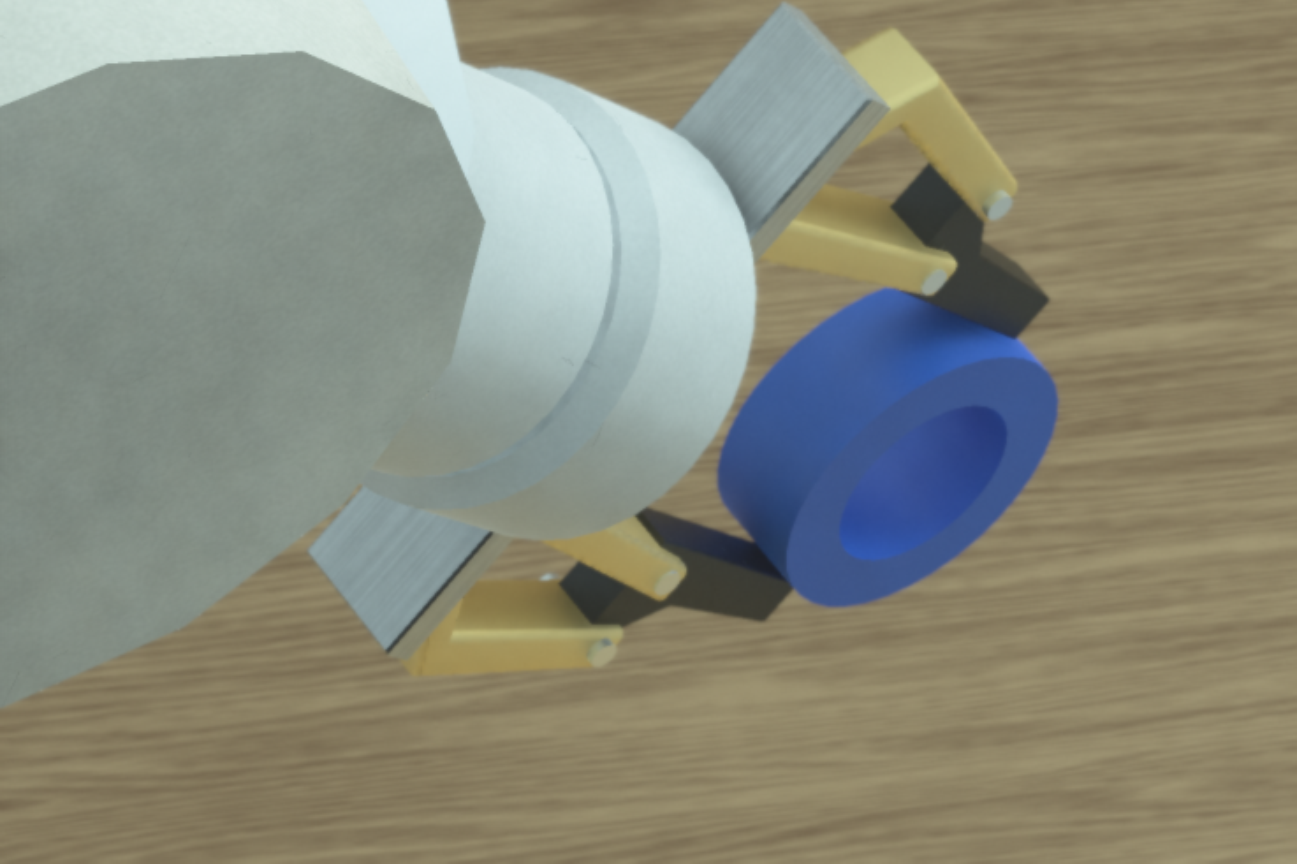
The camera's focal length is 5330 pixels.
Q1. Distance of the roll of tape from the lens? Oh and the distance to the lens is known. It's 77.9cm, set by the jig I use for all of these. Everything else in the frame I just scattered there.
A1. 77.9cm.

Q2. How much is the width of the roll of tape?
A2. Roughly 4.7cm.

